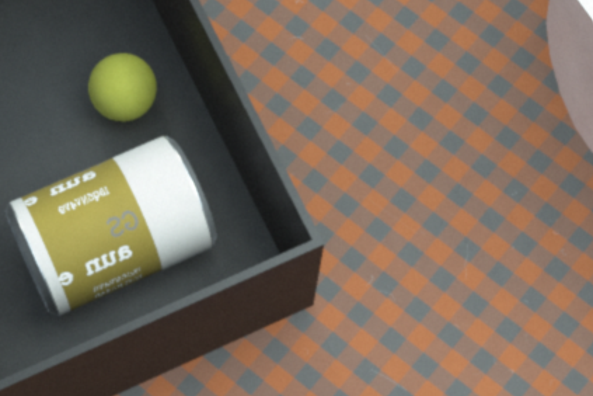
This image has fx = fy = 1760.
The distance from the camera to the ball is 43 inches.
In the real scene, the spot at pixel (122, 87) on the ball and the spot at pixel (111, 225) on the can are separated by 4.2 inches, point to point.
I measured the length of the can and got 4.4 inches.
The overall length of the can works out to 4.4 inches.
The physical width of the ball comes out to 1.6 inches.
